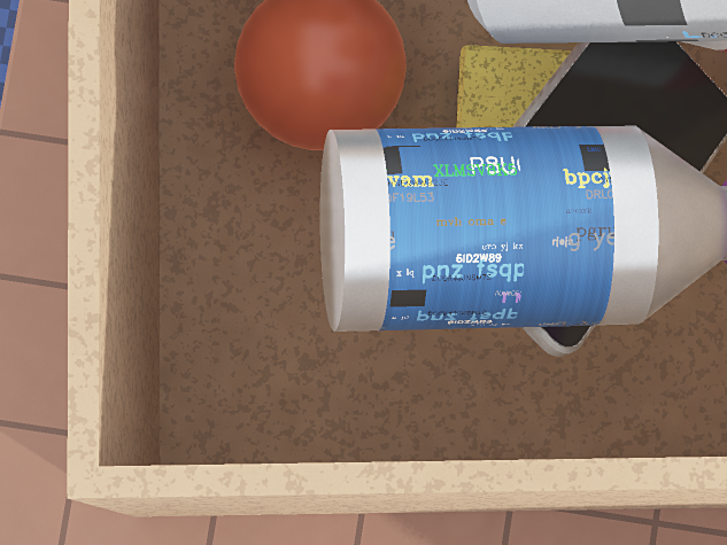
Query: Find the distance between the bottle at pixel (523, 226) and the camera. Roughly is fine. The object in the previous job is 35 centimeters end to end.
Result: ~94 centimeters
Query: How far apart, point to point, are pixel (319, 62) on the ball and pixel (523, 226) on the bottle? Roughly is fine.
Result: ~16 centimeters
